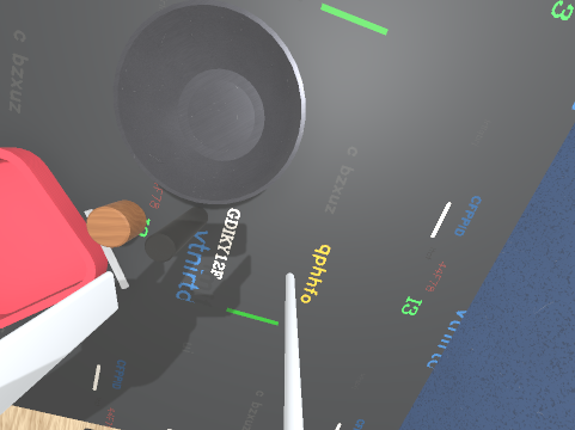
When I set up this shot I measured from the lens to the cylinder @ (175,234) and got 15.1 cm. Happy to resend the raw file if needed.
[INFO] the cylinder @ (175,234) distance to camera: 15.1 cm
